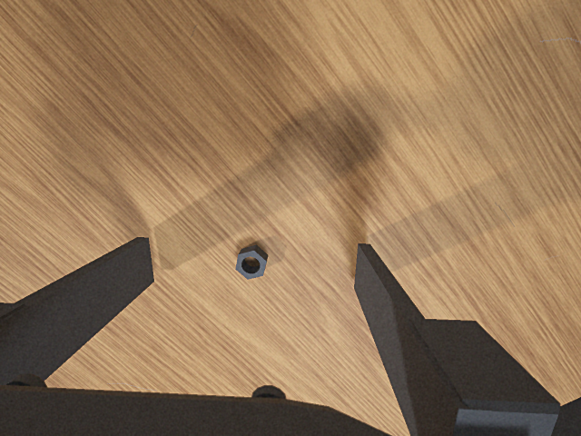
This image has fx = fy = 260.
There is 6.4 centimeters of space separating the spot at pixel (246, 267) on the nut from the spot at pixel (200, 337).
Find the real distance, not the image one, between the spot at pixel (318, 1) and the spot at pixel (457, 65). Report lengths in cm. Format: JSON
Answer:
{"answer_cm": 6.9}
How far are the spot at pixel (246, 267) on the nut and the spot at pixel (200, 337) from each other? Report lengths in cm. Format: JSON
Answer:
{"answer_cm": 6.4}
